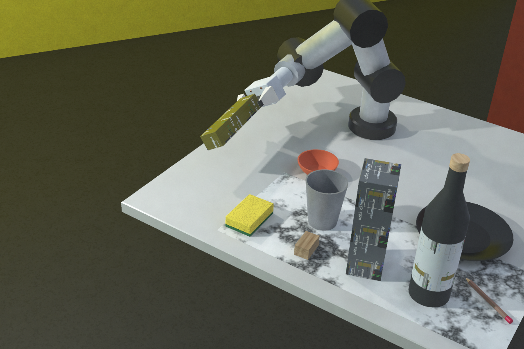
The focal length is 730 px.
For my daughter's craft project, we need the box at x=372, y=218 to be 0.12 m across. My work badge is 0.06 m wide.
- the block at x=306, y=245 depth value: 1.42 m
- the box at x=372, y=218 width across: 0.07 m
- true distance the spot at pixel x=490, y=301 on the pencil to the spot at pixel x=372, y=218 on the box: 0.27 m
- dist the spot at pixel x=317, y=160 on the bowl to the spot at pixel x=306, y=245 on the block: 0.32 m
